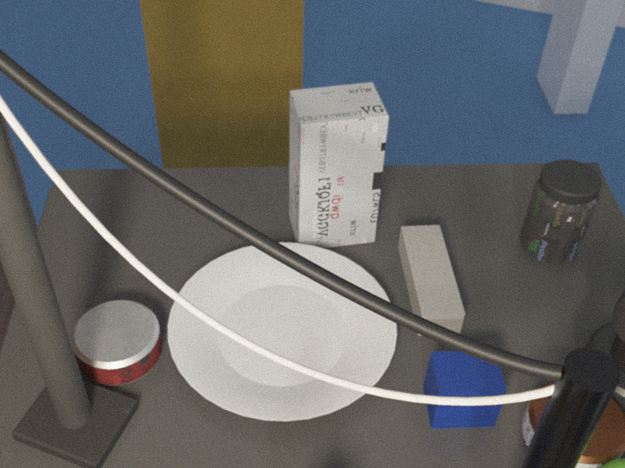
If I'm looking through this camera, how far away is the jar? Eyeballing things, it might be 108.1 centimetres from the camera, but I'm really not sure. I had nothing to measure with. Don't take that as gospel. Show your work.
Actual size ≈ 11.3 cm
Edges: (543, 261), (577, 161)
Size in the image = √((577 − 543)² + (261 − 161)²) = 106 px
Focal length ≈ 770 px
Distance = focal length × actual size ÷ size in the image = 770 × 11.3 ÷ 106 = 82.1 cm
